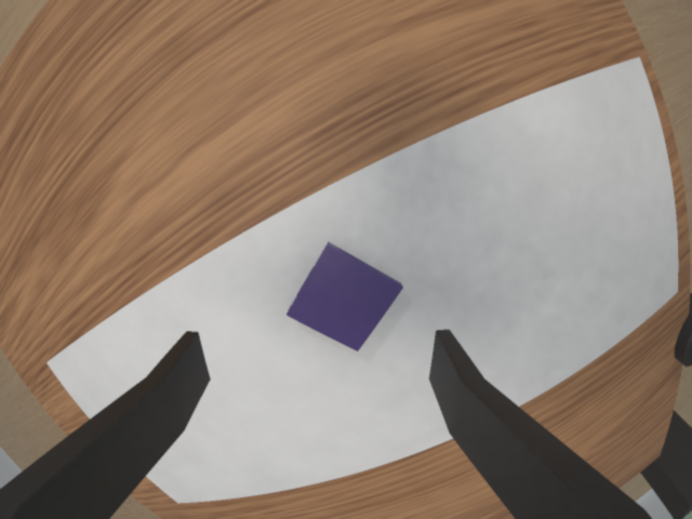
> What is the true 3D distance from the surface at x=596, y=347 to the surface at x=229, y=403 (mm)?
344 millimetres
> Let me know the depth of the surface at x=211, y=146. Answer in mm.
190 millimetres
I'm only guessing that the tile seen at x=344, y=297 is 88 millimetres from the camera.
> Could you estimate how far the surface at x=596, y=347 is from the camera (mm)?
238 millimetres
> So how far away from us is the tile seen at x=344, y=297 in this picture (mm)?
210 millimetres
